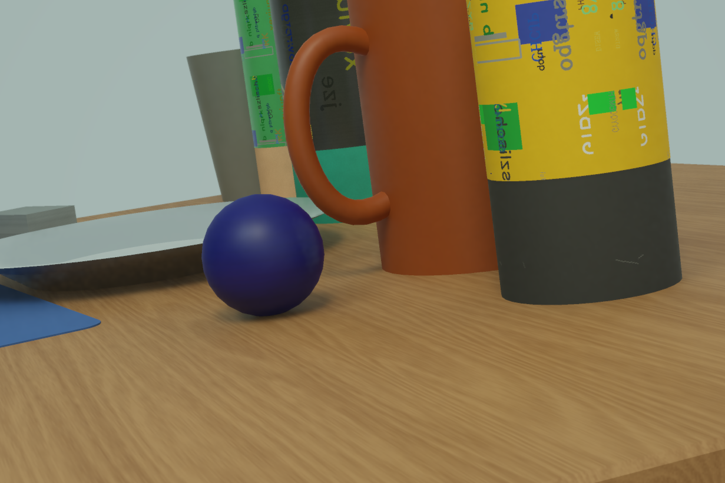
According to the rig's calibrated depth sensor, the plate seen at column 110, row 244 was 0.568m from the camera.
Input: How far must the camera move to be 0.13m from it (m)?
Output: 0.438m.
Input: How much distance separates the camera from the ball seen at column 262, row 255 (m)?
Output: 0.364m.
